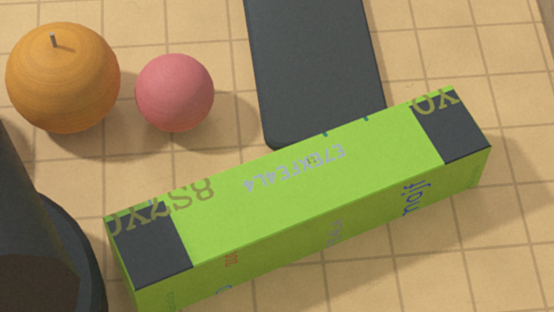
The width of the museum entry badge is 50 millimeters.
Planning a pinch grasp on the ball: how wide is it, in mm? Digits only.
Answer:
41
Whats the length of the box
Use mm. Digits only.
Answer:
195
